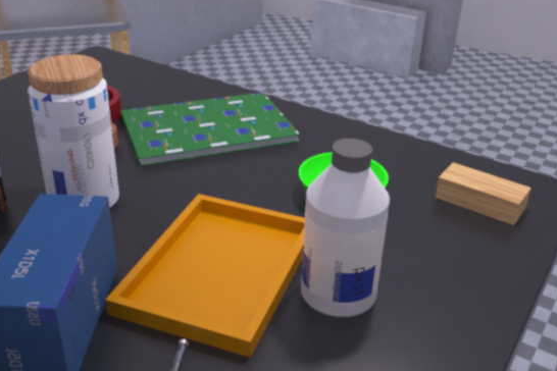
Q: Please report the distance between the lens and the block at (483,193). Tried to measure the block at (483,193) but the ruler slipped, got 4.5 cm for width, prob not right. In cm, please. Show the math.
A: Real span ≈ 4.2 cm
Edges: (476, 211), (488, 174)
Span in pixels = √((488 − 476)² + (211 − 174)²) = 39 px
Focal length ≈ 640 px
Distance = focal length × real span ÷ span in pixels = 640 × 4.2 ÷ 39 = 68.9 cm
